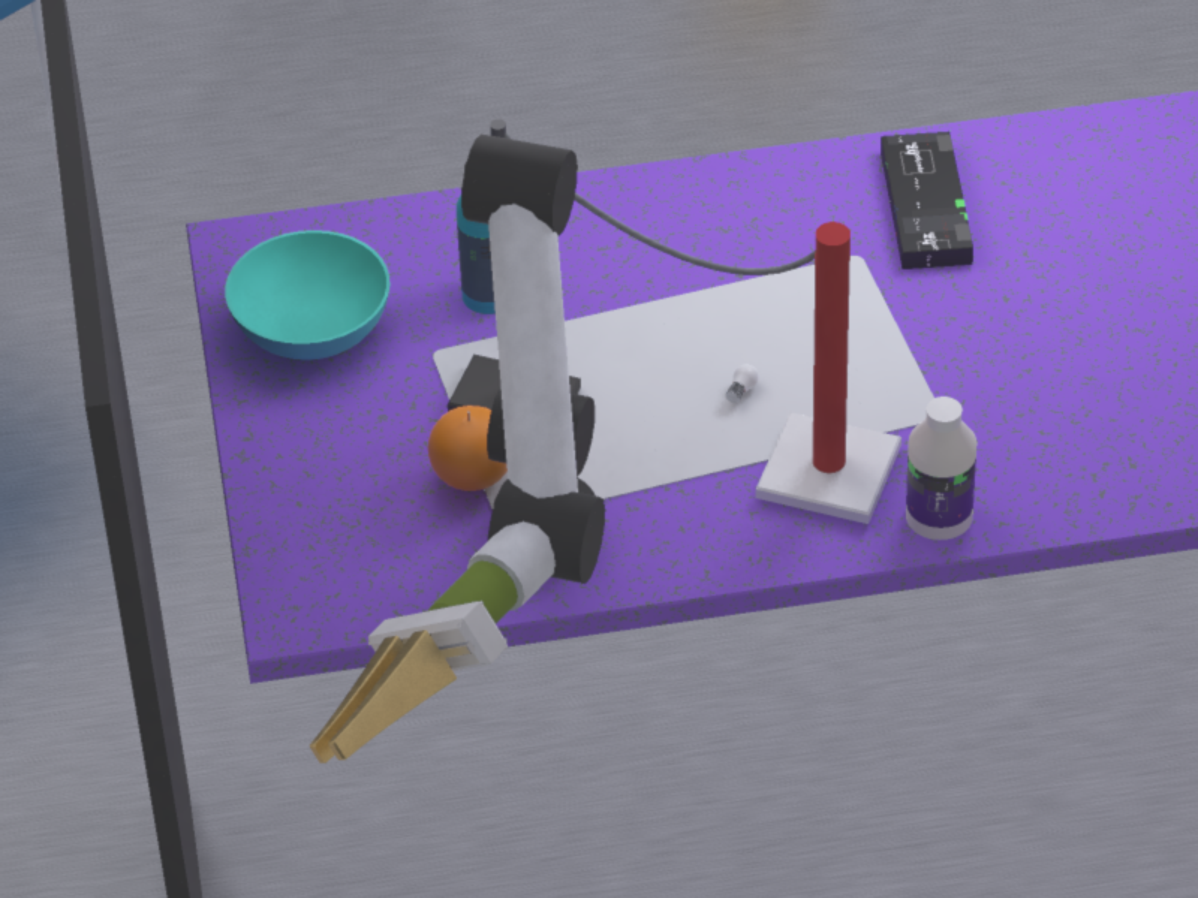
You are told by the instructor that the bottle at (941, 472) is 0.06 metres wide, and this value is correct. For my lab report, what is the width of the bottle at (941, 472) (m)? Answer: 0.06
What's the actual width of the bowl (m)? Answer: 0.15
